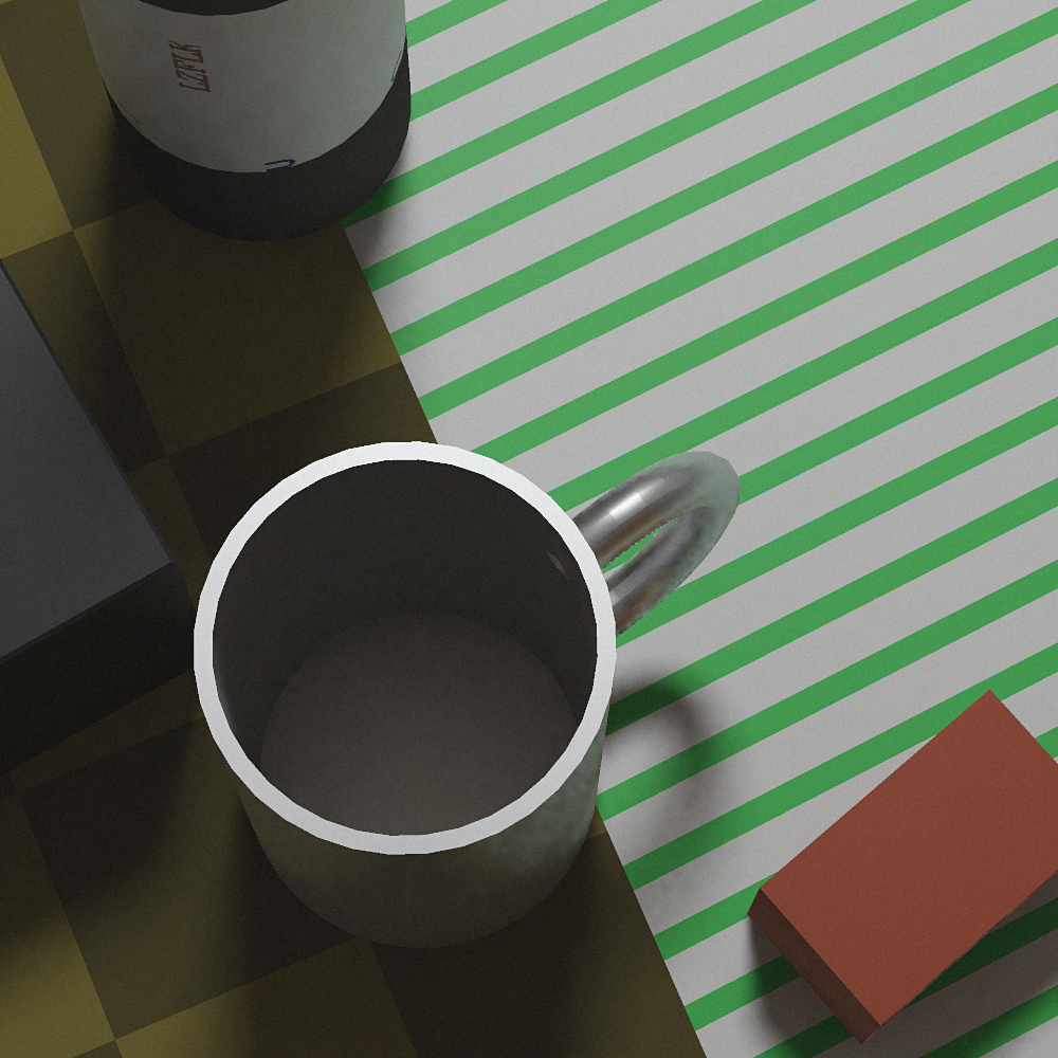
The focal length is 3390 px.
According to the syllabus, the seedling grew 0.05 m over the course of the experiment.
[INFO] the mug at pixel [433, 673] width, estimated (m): 0.07
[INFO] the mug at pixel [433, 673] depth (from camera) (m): 0.66
